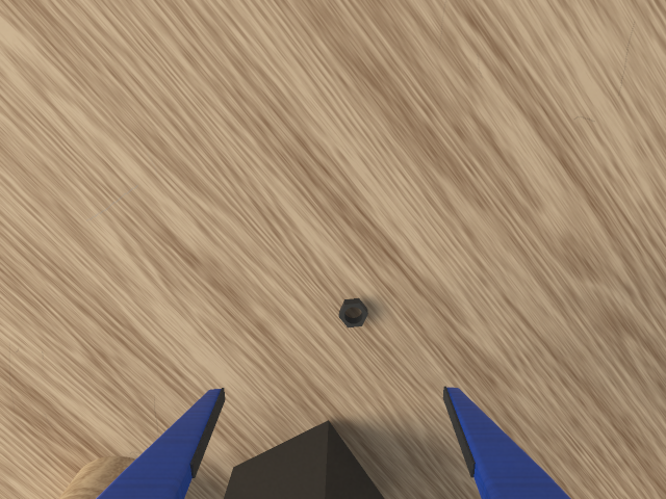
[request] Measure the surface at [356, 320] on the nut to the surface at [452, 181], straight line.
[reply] 63 millimeters.
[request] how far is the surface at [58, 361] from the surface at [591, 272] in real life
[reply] 213 millimeters.
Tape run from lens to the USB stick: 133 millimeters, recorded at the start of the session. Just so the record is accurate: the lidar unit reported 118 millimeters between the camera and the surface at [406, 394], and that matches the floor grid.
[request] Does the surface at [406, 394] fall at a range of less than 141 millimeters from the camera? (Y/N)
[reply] Y.
